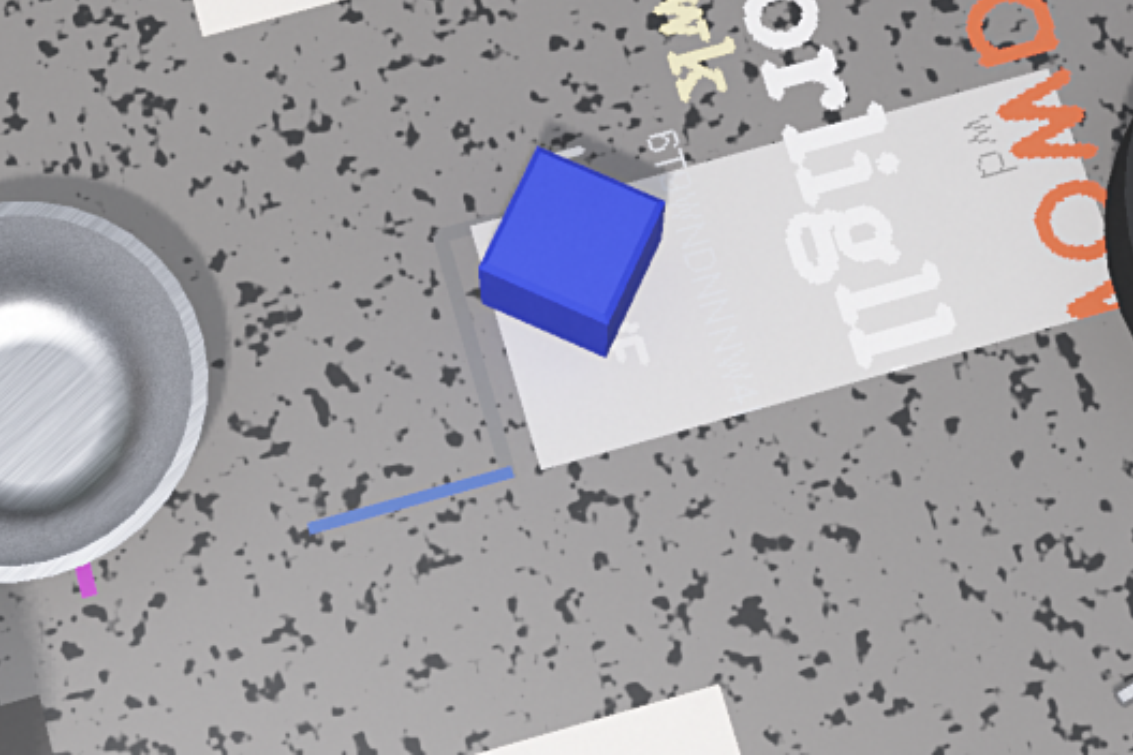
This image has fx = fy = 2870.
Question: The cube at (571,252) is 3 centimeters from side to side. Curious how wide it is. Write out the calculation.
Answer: True size = 3.0 cm (as stated)
There's nothing to calculate: the width is 3.0 cm.
